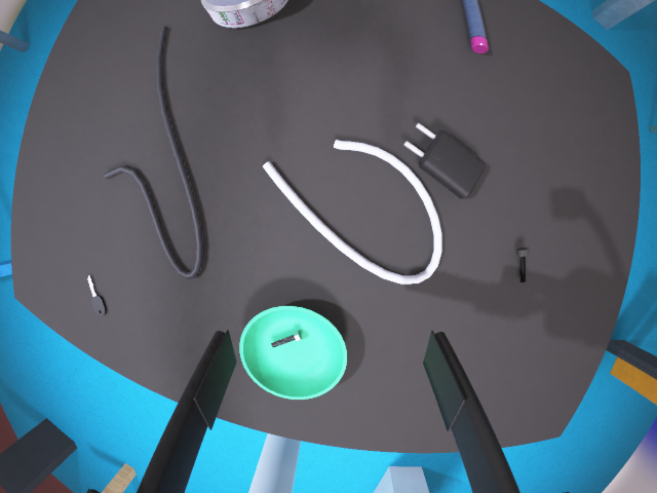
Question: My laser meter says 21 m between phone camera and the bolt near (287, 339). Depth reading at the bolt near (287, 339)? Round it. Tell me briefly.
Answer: About 21 cm, going by the photo. Is 21 m a typo?

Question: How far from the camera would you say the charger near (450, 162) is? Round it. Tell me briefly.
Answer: That's 19 cm.

